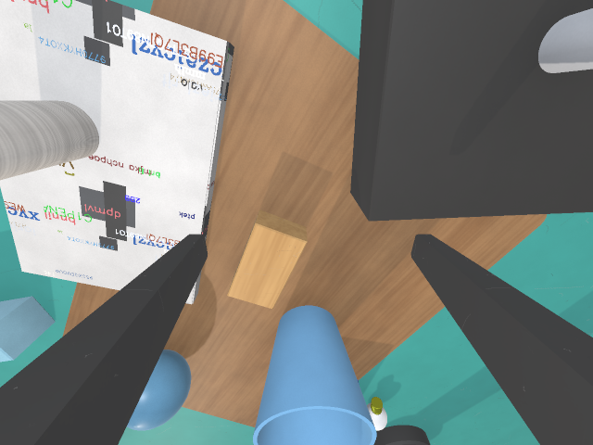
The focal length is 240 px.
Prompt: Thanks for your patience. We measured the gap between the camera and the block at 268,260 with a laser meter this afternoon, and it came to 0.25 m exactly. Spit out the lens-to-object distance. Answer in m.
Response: 0.25 m.

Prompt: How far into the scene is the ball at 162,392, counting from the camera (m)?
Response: 0.295 m.

